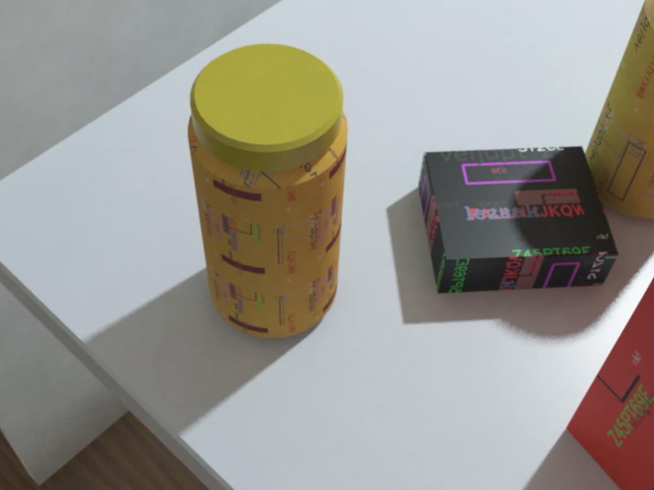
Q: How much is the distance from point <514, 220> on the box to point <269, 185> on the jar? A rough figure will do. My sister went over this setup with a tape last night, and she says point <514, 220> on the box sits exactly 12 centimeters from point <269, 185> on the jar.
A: 12 centimeters
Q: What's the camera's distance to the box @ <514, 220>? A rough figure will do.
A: 33 centimeters
